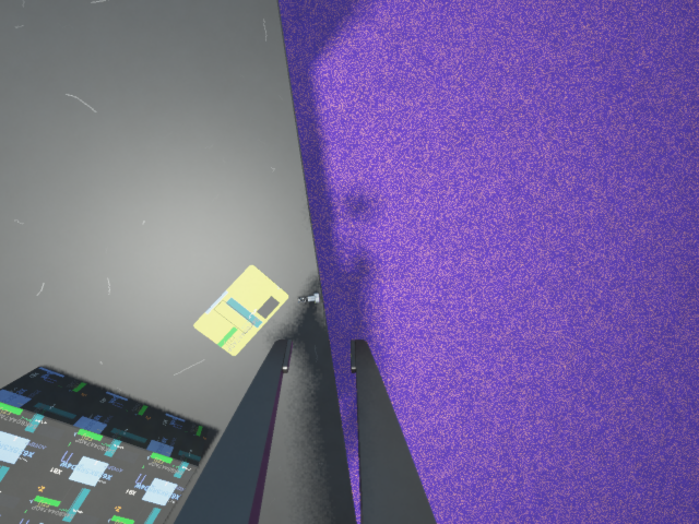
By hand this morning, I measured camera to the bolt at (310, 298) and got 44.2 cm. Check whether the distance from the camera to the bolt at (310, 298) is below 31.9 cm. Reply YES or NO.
NO.
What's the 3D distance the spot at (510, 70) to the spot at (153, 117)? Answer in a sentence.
The segment joining the spot at (510, 70) and the spot at (153, 117) has a length of 177.6 cm.
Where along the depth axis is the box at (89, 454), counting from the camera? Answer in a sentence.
In camera coordinates, the box at (89, 454) has a depth of 32.1 cm.
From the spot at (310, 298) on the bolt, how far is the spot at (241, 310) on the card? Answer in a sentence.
A string stretched from the spot at (310, 298) on the bolt to the spot at (241, 310) on the card would measure 10 cm.
